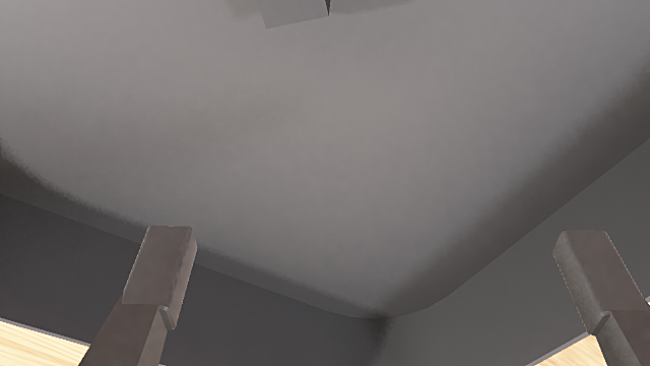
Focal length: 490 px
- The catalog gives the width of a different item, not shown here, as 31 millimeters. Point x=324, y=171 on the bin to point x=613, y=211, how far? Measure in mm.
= 119
